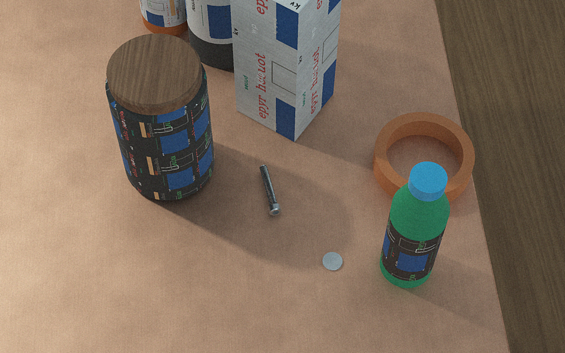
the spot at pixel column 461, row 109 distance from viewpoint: 211 centimetres
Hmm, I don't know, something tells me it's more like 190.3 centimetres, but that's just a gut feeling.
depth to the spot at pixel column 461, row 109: 211 centimetres
